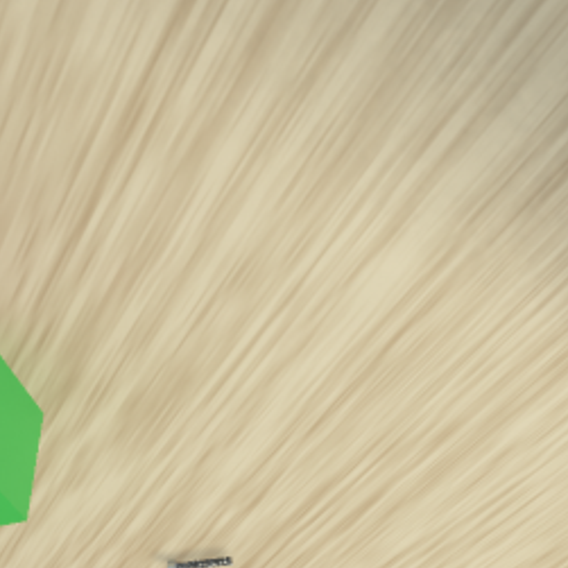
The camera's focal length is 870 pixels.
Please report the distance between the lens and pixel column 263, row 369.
27.9 cm
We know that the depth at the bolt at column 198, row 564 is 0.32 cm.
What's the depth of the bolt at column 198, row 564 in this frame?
About 35.2 cm, going by the photo. Is 0.32 cm a typo?
